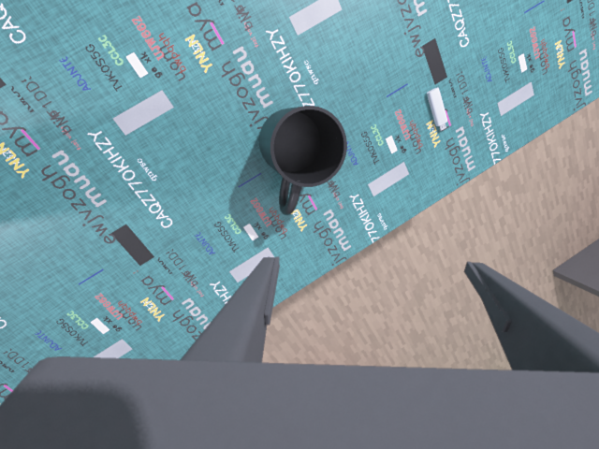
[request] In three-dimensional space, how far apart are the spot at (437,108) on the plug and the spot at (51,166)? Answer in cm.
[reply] 41.2cm
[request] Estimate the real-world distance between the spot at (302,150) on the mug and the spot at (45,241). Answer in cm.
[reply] 27.8cm
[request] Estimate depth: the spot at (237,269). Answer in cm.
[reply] 39.3cm
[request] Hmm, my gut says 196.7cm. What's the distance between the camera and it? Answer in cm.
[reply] 39.3cm
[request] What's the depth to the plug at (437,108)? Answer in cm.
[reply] 38.4cm
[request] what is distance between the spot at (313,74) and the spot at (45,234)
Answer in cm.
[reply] 31.6cm
